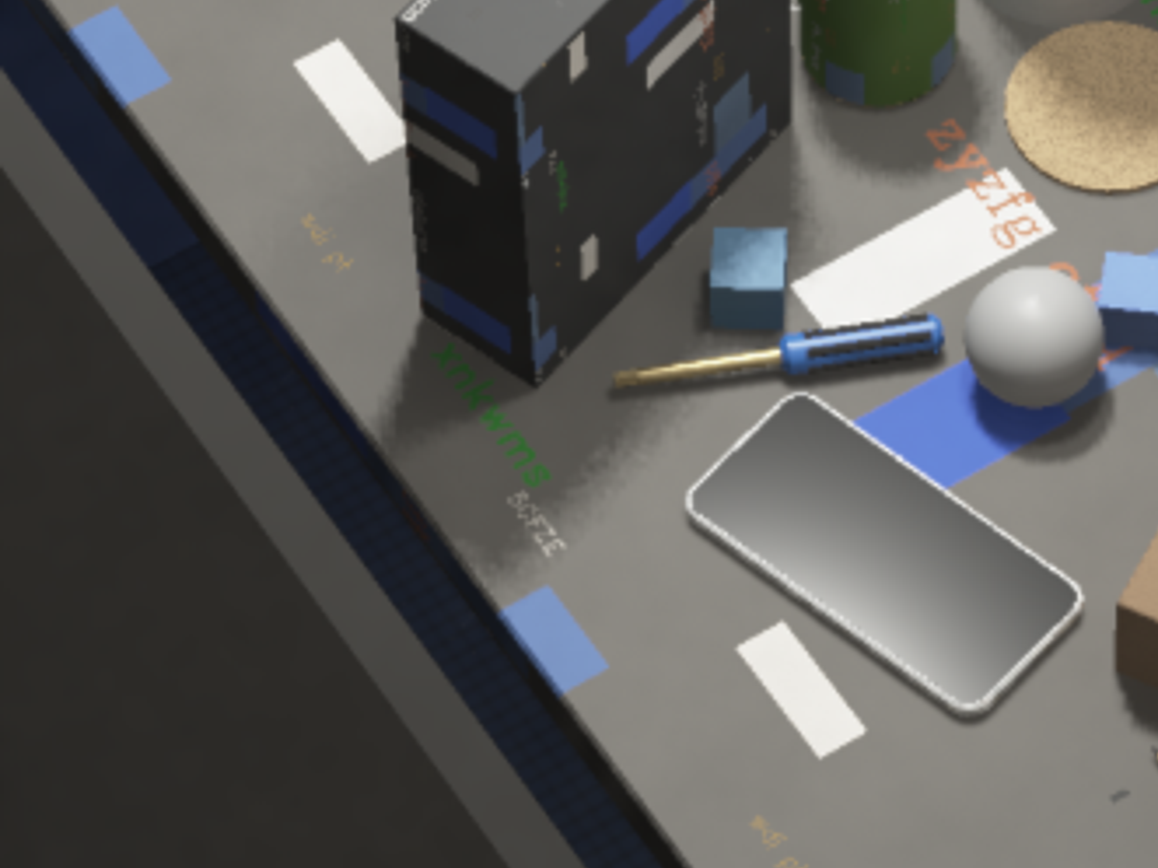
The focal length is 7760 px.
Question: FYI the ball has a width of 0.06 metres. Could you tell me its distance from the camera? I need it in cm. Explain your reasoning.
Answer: Actual span ~ 6.0 cm (as stated)
Opposite edges: (967, 336), (1103, 336)
Apparent span = 1103 - 967 = 136 px
Depth = focal length * actual span / apparent span = 7760 * 6.0 / 136 = 342.4 cm
